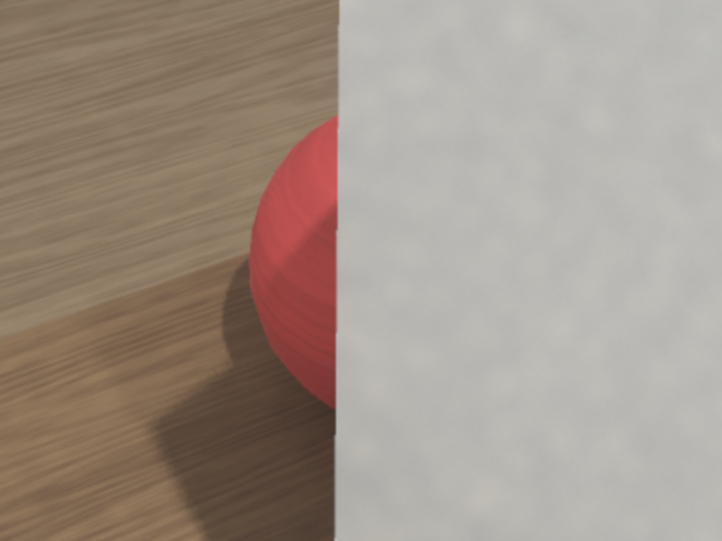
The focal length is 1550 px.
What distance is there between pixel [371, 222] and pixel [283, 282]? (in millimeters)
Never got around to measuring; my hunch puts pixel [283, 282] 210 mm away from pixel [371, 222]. In the real scene, pixel [371, 222] and pixel [283, 282] are separated by 121 mm, point to point.
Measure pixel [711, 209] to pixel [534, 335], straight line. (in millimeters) From pixel [711, 209] to pixel [534, 335] it is 32 mm.
